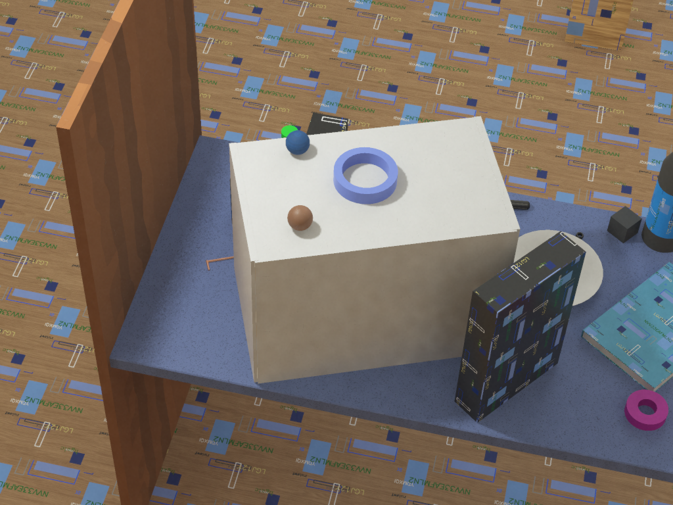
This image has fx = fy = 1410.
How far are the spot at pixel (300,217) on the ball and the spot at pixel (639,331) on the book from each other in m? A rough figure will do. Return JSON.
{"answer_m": 0.7}

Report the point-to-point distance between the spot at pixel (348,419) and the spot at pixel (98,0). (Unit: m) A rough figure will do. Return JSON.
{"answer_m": 1.5}

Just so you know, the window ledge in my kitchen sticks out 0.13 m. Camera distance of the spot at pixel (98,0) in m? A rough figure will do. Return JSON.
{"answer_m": 4}

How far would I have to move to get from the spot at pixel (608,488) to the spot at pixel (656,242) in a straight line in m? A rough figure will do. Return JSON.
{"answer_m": 0.7}

